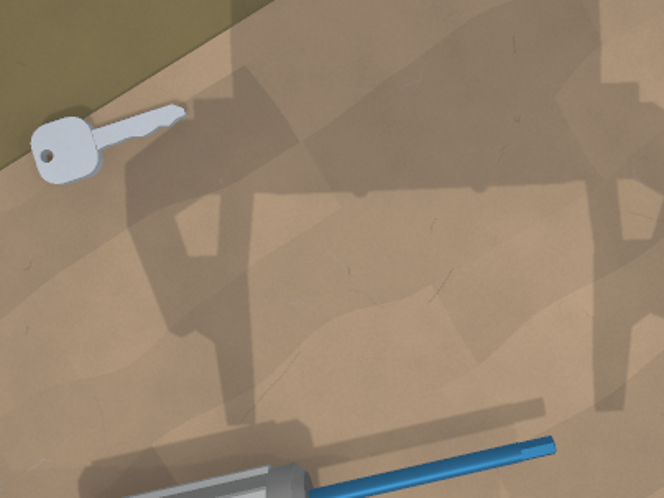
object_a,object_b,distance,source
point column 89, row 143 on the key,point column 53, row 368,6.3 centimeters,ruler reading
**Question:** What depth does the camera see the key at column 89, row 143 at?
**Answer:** Depth: 18.4 centimeters.

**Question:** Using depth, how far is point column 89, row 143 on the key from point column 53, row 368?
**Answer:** I get 6.3 centimeters.

